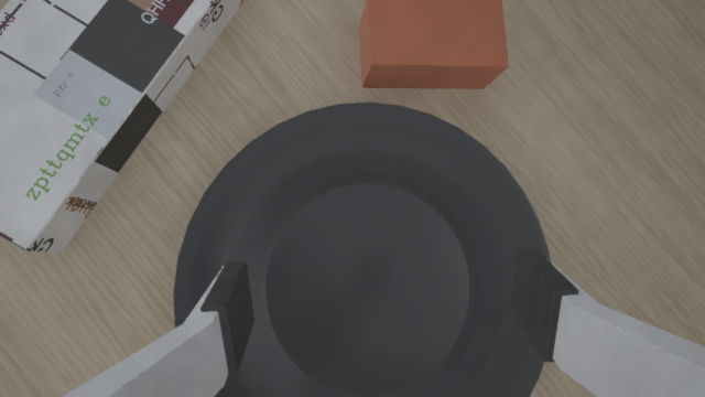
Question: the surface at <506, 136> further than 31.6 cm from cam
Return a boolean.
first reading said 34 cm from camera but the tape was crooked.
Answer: False

